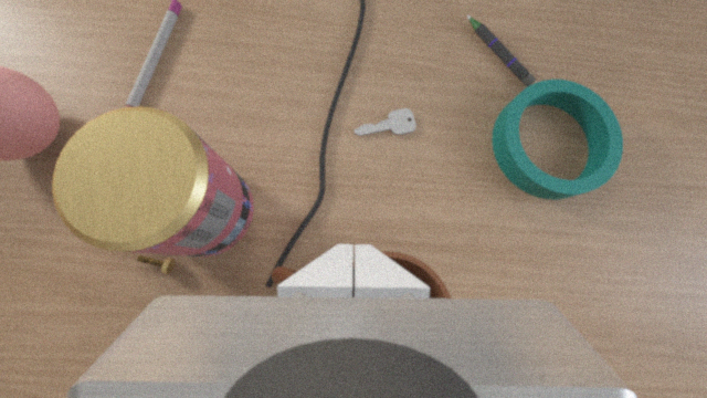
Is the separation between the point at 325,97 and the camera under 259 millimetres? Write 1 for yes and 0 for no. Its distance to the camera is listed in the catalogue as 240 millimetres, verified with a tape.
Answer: 1
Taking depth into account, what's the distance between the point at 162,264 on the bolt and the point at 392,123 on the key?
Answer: 171 millimetres
